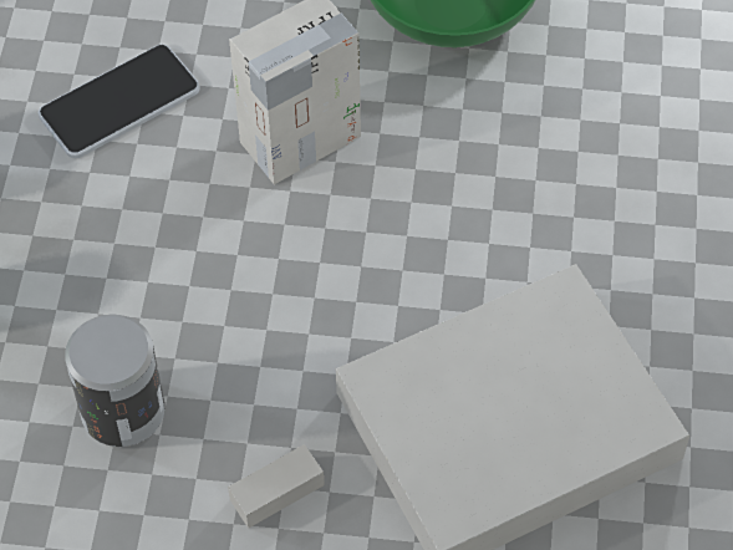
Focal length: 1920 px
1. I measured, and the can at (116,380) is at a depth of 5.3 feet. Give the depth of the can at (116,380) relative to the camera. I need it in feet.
5.3
